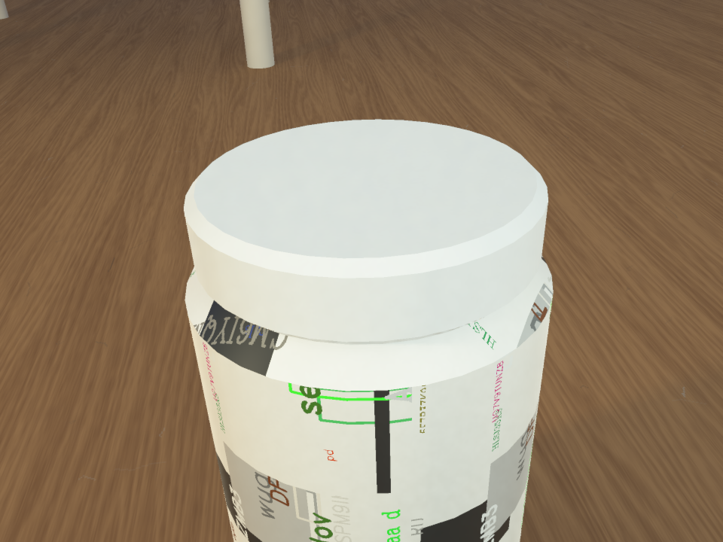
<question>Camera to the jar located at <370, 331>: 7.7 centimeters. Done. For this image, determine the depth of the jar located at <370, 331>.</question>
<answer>7.7 centimeters</answer>
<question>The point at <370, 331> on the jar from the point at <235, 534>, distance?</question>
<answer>~5.6 centimeters</answer>
